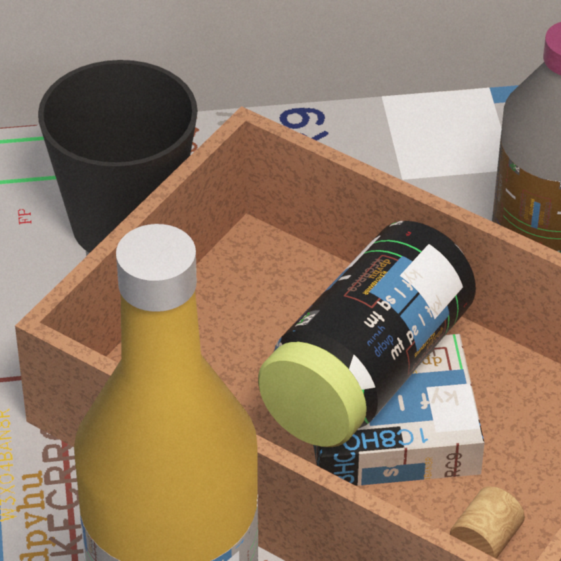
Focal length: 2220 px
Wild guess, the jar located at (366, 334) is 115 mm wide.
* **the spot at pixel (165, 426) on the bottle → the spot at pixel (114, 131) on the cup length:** 416 mm
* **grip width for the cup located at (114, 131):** 89 mm
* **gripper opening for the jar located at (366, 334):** 61 mm
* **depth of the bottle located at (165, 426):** 884 mm
